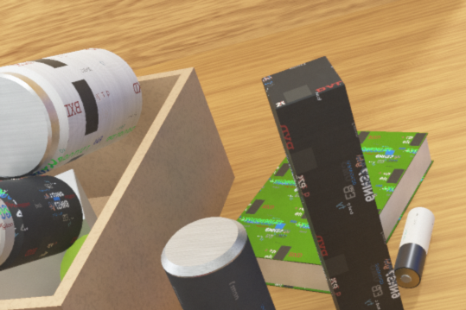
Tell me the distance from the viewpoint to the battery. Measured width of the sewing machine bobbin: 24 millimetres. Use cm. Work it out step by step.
True size ≈ 2.0 cm
Opposite edges: (400, 244), (427, 251)
Size in the image = √((427 - 400)² + (251 - 244)²) = 28 px
Focal length ≈ 840 px
Depth = focal length · true size / size in the image = 840 · 2.0 / 28 = 60.0 cm
